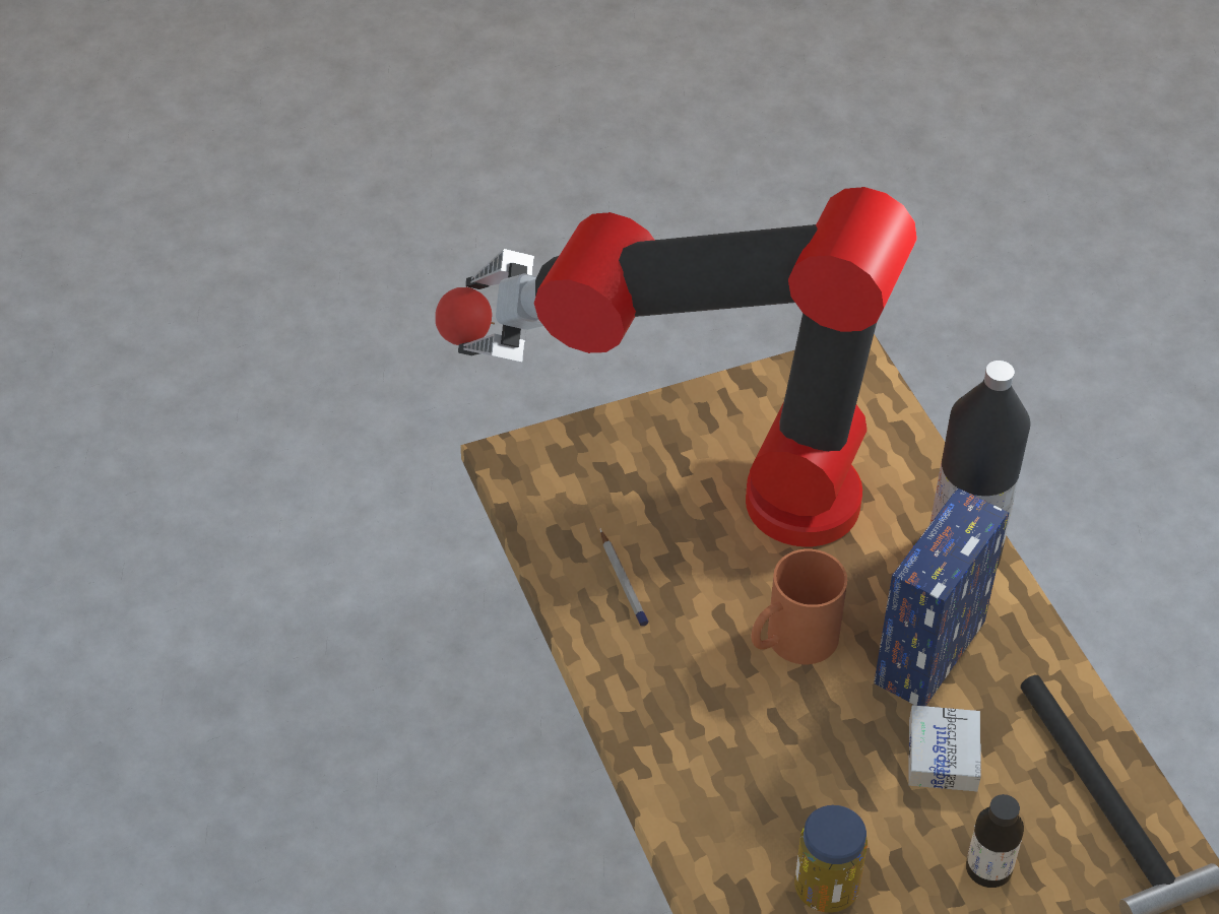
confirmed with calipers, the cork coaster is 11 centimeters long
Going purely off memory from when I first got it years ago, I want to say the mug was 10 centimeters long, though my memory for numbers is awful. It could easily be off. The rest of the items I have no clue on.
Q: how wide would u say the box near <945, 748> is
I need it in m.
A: I'd estimate 0.08 m.
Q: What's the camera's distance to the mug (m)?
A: 2.47 m or so.
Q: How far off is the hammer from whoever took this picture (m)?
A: Depth: 2.37 m.
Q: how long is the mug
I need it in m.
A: around 0.13 m
